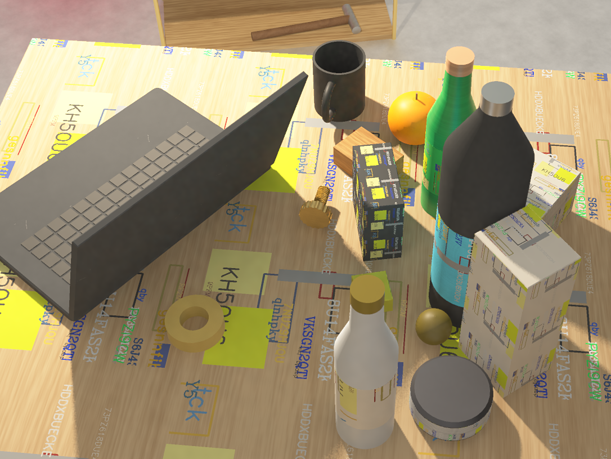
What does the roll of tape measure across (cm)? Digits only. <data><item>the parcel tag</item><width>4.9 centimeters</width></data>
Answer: 6.3
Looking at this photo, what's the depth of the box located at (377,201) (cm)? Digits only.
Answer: 108.6
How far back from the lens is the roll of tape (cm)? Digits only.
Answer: 106.2
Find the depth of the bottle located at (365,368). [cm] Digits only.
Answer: 88.7
